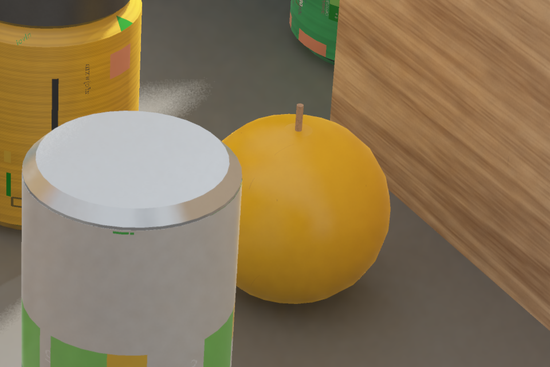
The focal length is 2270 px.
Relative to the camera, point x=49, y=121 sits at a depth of 839 millimeters.
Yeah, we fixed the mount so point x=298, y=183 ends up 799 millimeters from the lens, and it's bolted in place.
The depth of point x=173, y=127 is 698 millimeters.
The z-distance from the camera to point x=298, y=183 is 799 millimeters.
